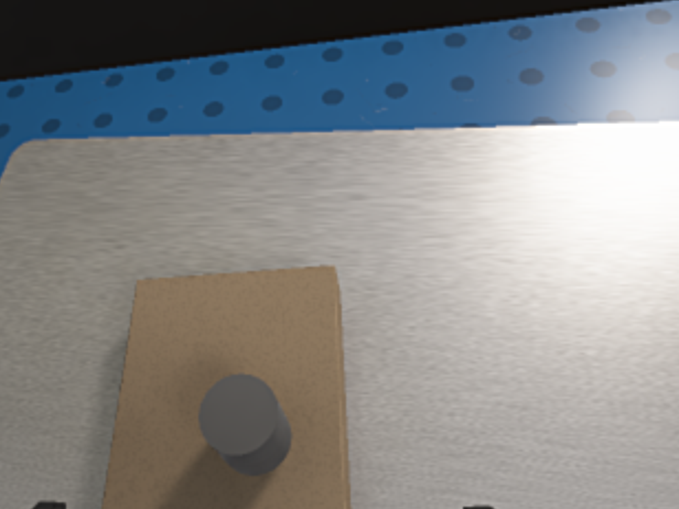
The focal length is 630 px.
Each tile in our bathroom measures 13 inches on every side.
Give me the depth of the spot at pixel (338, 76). 15 inches
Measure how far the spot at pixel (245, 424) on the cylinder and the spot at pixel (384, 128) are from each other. 7.7 inches
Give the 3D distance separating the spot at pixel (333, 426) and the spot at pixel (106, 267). 6.1 inches
